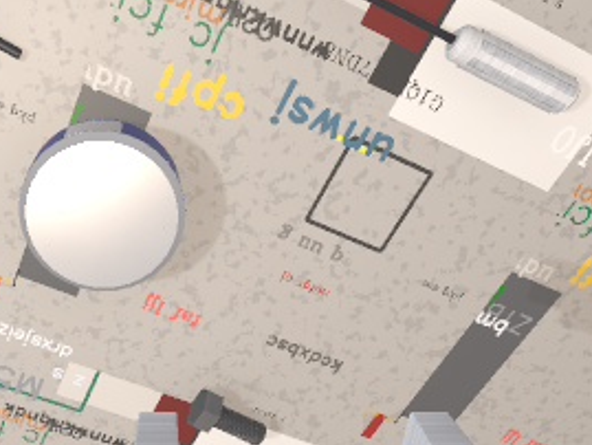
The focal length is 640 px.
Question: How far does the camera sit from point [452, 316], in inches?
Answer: Approx. 16.7 inches

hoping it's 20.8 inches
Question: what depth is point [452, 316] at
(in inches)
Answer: Approx. 16.7 inches

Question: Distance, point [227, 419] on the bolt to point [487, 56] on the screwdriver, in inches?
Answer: Approx. 9.4 inches

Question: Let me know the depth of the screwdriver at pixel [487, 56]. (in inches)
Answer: Approx. 13.9 inches

